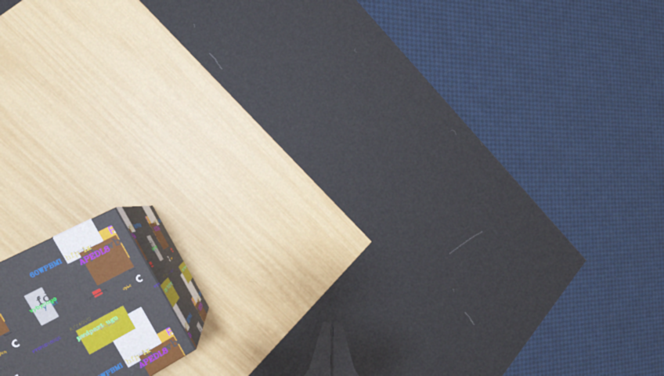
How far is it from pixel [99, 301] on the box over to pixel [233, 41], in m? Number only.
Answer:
0.211
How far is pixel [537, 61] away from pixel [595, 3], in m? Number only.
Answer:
0.414
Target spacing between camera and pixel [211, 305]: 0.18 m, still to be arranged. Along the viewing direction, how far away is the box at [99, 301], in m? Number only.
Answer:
0.192
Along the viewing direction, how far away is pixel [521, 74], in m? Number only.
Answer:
1.488
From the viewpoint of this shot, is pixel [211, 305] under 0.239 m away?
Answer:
No.
